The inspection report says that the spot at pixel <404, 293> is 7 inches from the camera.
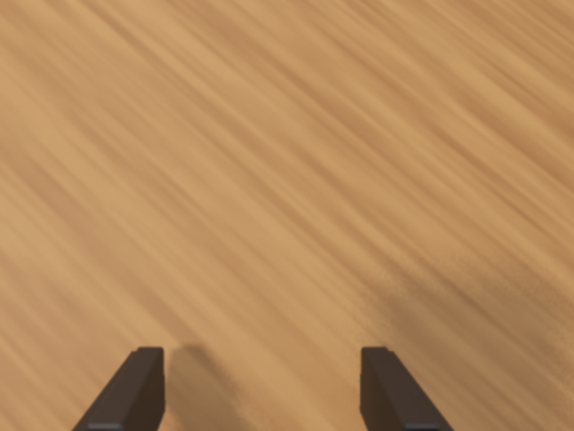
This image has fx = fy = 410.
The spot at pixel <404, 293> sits 7 inches from the camera.
